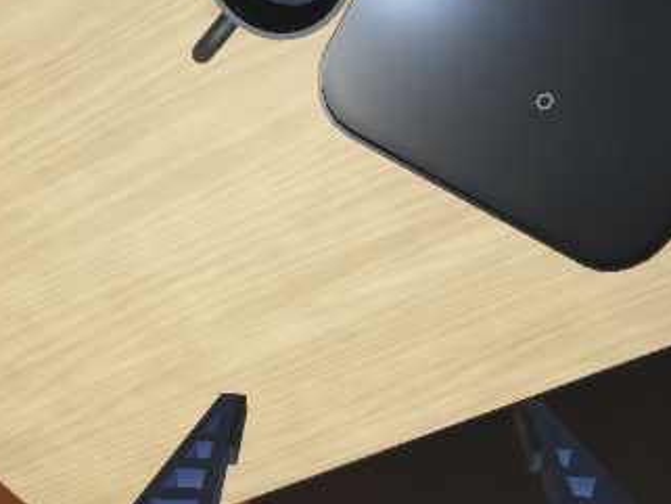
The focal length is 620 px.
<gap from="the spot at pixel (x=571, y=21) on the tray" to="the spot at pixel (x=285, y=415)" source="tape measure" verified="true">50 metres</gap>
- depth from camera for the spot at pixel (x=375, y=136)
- ~0.396 metres
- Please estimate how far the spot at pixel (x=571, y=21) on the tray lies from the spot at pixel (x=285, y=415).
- 50 metres can't be right. It looks like about 0.364 metres.
